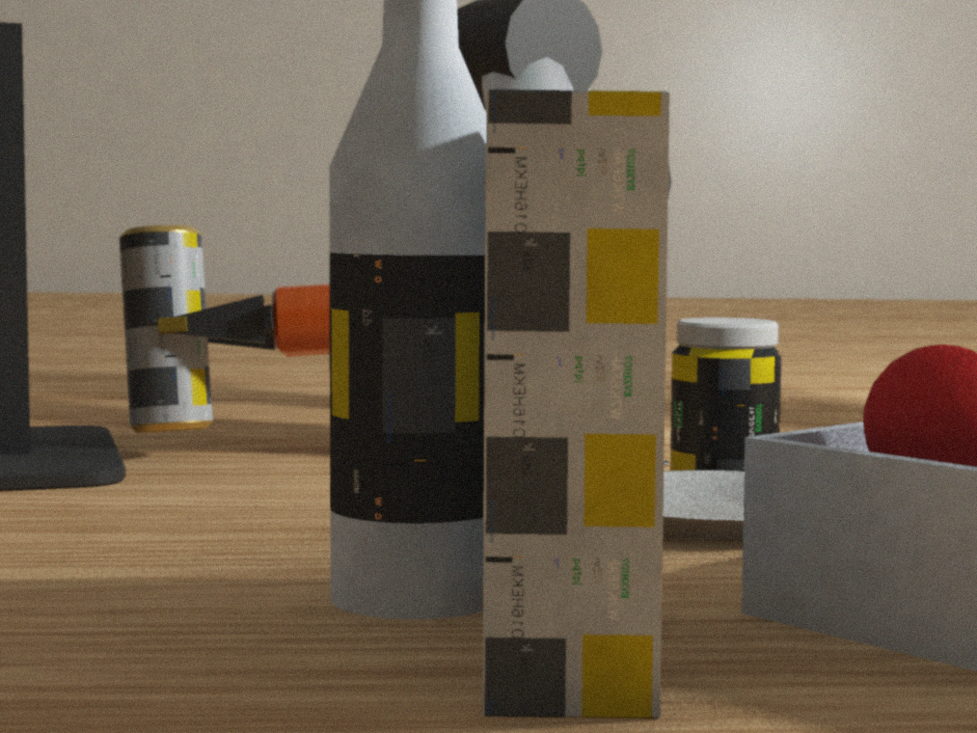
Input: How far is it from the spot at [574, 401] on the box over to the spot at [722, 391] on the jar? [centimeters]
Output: 45.4
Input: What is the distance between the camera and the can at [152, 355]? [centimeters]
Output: 106.6
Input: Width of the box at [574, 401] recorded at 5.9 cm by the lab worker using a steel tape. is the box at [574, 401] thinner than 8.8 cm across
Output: yes
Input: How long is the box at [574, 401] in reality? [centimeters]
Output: 20.8
